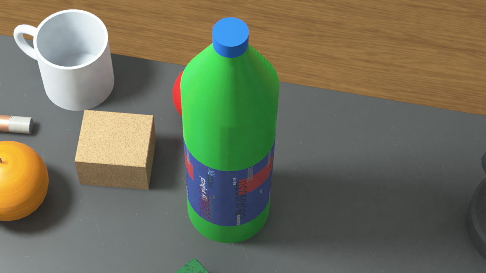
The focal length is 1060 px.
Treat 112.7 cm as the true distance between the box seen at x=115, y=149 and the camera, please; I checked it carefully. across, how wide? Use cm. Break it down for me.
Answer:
Depth ≈ 112.7 cm, as given
Endpoints: (77, 146), (154, 152)
Size in pixels = √((154 − 77)² + (152 − 146)²) = 77 px
True size = depth × size in pixels ÷ focal length = 112.7 × 77 ÷ 1060 = 8.2 cm
